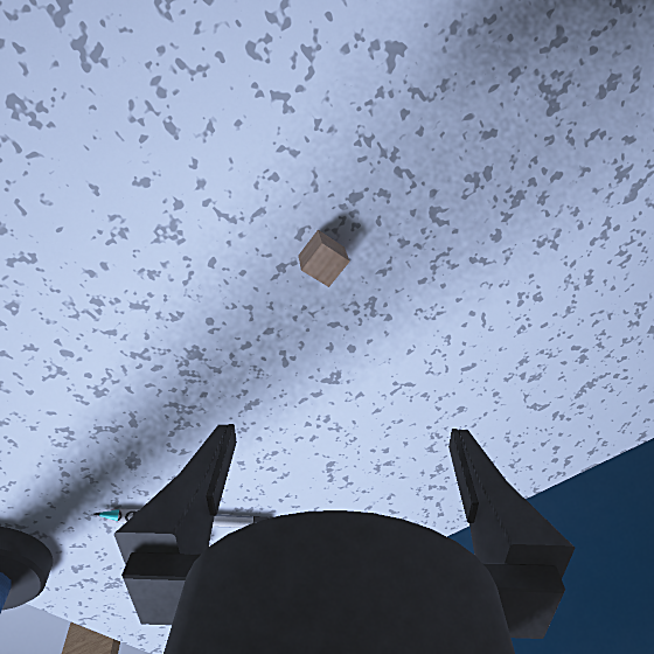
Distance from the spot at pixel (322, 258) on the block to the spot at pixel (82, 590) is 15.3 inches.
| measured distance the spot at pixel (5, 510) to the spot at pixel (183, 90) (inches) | 13.1 |
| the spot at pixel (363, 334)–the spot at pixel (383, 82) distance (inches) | 5.8 |
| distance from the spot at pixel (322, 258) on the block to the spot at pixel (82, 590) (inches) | 15.3 |
